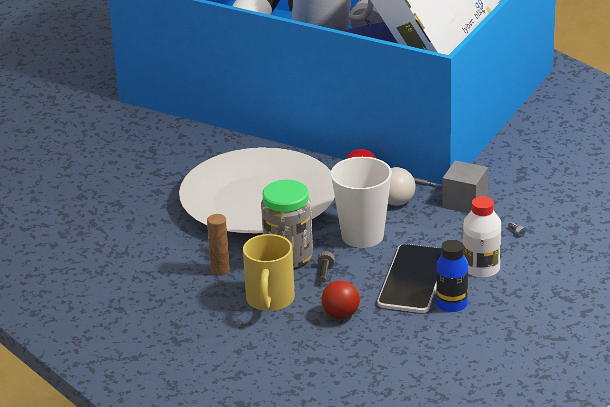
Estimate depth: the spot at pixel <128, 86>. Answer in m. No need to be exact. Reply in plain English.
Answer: The depth at the spot at pixel <128, 86> is 3 m.
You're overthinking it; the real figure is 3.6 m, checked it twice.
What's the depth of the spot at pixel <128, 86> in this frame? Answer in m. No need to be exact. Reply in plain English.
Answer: The range from the camera to the spot at pixel <128, 86> is 3.6 m.
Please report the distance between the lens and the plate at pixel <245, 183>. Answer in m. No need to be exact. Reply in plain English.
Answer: Relative to the camera, the plate at pixel <245, 183> sits at a depth of 3.4 m.
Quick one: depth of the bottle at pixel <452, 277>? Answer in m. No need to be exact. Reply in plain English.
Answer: The camera sees the bottle at pixel <452, 277> at a depth of 3 m.
